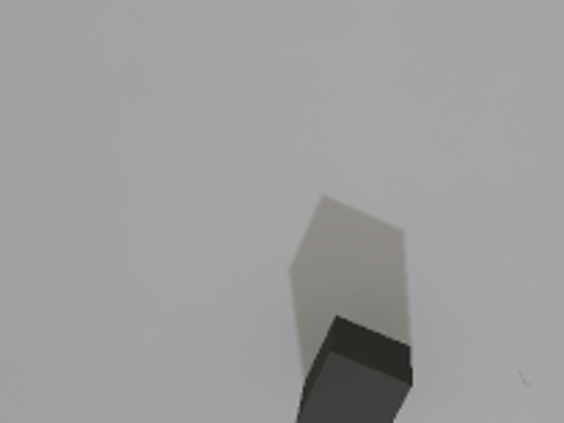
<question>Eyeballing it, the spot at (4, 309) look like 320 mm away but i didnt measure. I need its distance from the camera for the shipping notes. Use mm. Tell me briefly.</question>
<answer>Maybe 213 mm.</answer>
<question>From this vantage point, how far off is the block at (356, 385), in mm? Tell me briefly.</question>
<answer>186 mm.</answer>
